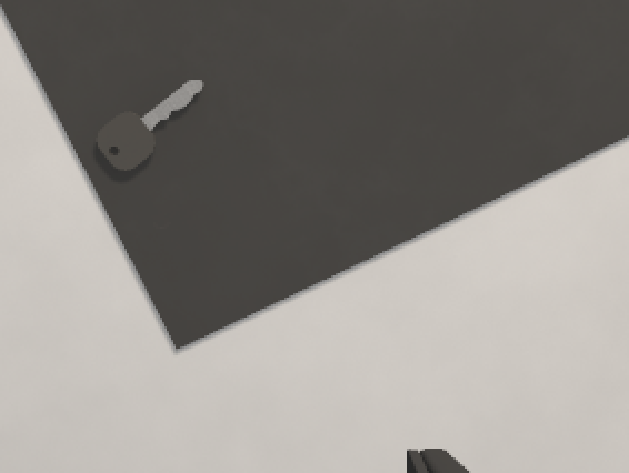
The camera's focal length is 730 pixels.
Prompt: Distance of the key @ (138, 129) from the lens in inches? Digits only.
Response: 11.6

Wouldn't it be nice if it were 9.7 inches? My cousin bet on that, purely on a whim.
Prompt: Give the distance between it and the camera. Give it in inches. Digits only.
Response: 11.6

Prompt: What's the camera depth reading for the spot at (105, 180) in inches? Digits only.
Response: 11.8

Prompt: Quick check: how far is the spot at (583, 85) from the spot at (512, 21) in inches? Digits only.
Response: 1.6

